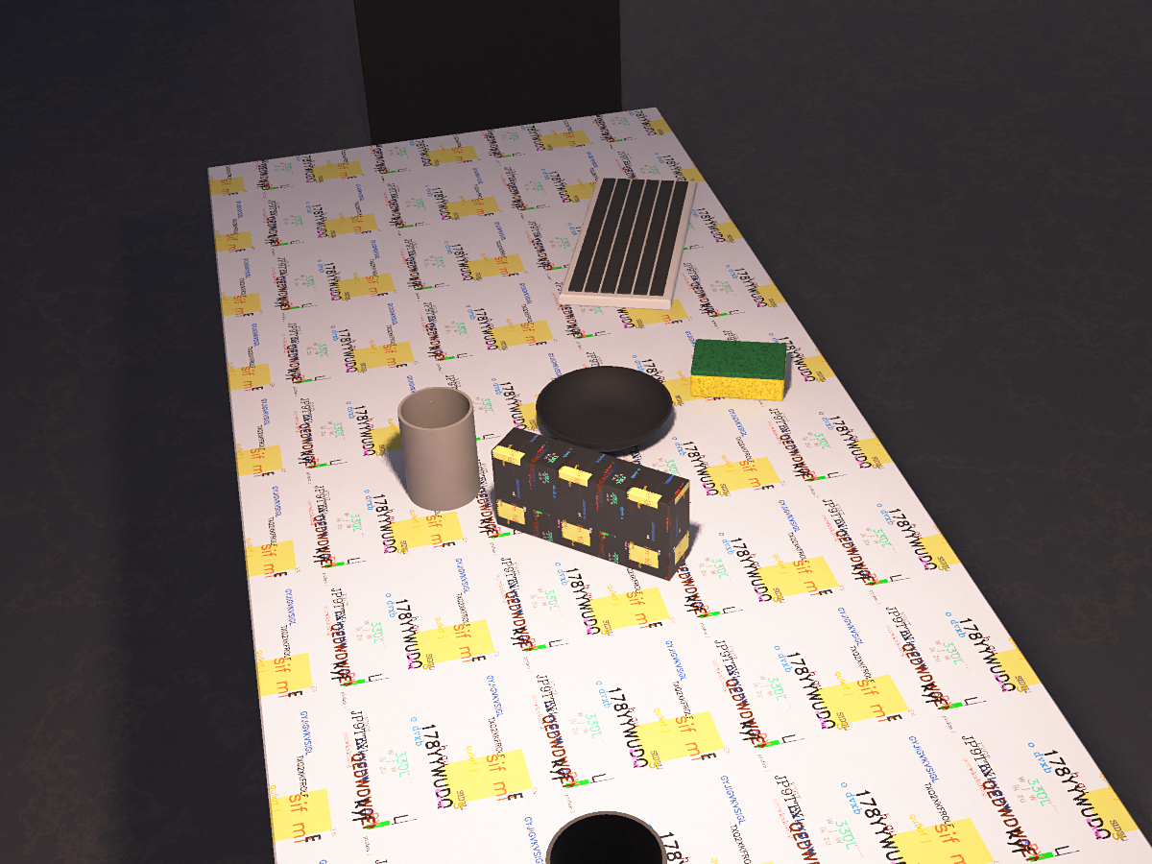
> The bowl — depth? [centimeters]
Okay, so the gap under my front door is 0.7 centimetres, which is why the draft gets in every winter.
164
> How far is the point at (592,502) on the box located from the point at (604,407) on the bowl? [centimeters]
24
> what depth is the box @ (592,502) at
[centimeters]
141
